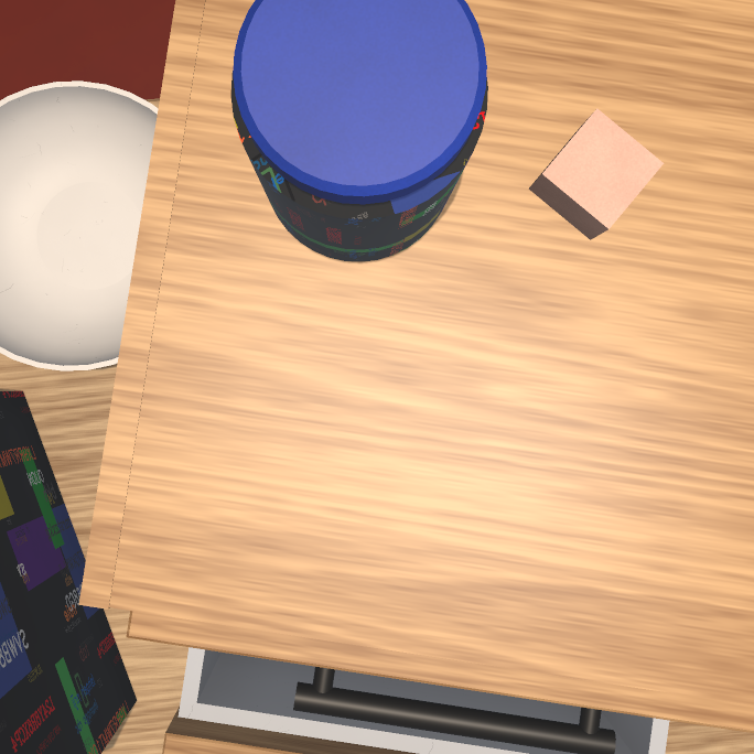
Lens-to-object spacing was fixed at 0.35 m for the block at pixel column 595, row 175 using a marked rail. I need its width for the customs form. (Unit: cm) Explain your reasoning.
Distance from the camera = 35.0 cm, as given
Edges: (562, 148), (629, 203)
Span in pixels = sqrt((629 - 562)^2 + (203 - 148)^2) = 87 px
Focal length: about 1110 px
Real span = distance from the camera * span in pixels / focal length = 35.0 * 87 / 1110 = 2.7 cm
